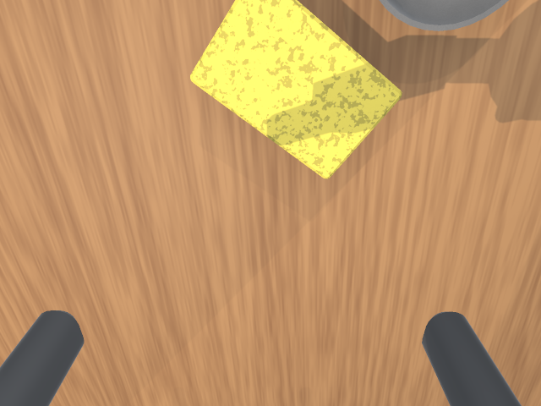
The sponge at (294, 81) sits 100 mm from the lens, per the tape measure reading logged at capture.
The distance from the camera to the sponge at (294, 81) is 100 mm.
